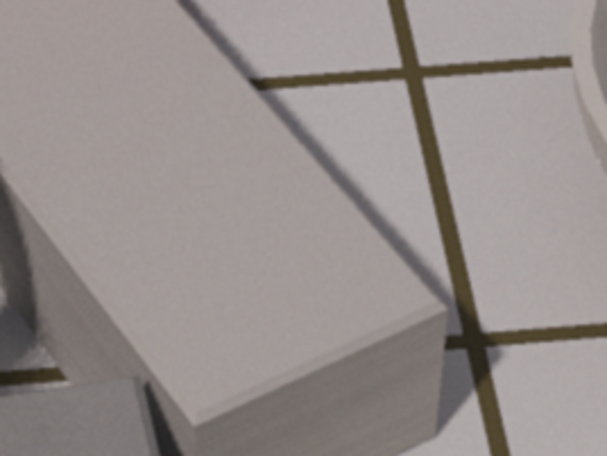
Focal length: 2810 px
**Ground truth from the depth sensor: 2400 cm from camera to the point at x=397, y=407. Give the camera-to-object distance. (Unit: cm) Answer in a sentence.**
It looks closer to 40.5 cm, so I'd double-check that 2400 cm.

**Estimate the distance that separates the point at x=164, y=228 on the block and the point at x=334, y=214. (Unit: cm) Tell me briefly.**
About 2.5 cm, straight-line.

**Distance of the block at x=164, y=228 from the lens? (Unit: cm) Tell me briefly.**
40.3 cm from the camera.

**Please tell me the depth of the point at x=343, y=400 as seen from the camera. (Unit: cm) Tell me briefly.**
Estimated at 39.6 cm.

